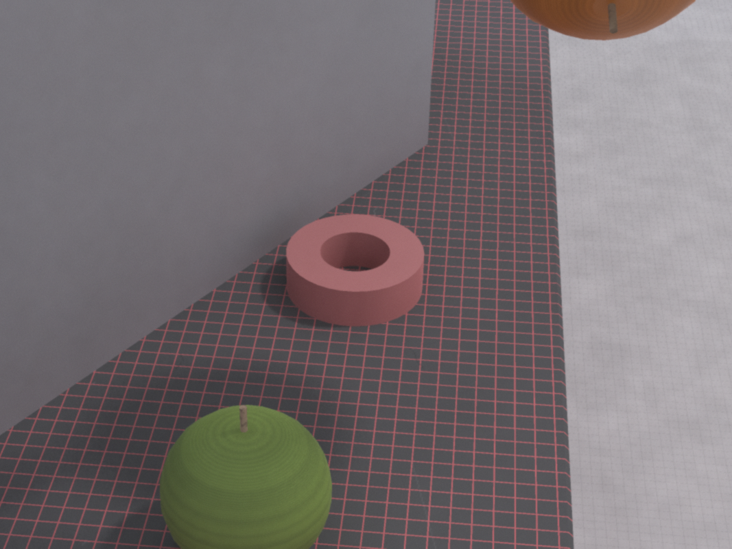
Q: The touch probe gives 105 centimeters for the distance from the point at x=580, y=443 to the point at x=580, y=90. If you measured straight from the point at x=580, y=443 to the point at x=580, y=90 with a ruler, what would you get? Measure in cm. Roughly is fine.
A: 105 centimeters.
